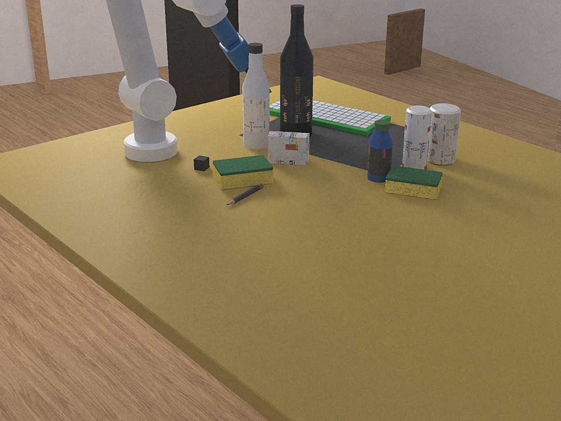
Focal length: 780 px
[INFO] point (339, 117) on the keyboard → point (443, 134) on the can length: 0.34 meters
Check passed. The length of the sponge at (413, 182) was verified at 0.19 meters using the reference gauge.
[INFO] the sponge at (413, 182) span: 0.19 meters
